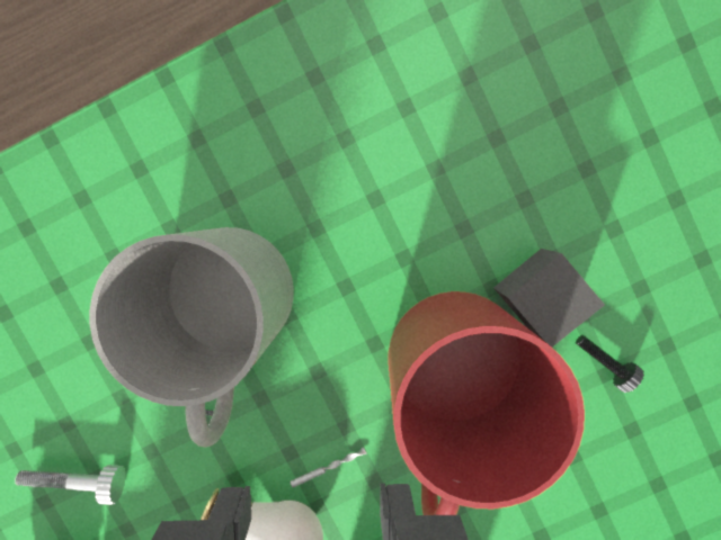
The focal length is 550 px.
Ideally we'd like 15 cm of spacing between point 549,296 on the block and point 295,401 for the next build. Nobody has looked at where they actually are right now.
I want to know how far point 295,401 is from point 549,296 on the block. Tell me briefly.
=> About 18 cm apart.
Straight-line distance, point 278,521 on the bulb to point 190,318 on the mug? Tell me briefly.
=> About 14 cm, straight-line.
